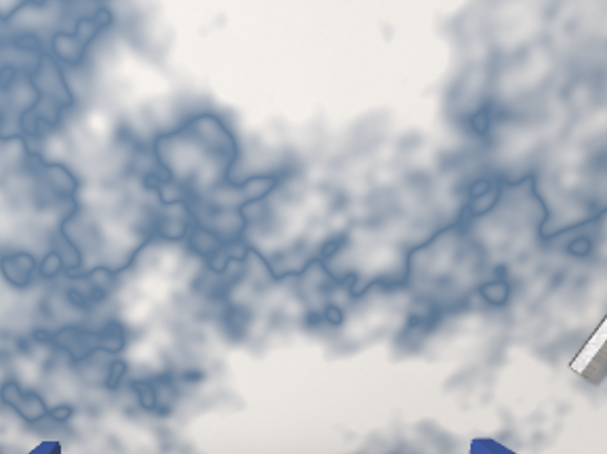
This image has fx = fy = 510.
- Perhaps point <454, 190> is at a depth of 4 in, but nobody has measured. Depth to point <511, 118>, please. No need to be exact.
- Approx. 5 in.
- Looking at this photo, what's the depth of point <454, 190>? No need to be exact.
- Approx. 5 in.
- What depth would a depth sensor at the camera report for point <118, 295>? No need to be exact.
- Approx. 5 in.
